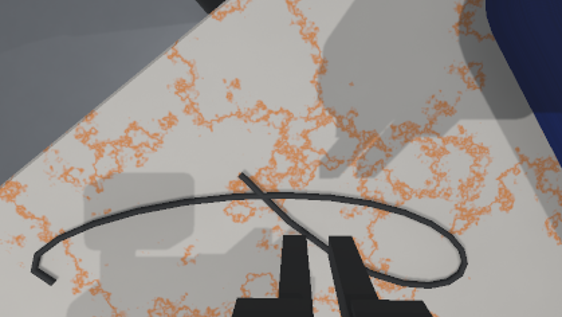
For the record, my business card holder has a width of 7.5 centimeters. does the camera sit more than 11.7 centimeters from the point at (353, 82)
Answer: Yes
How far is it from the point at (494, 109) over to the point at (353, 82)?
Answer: Somewhere around 8.2 centimeters.
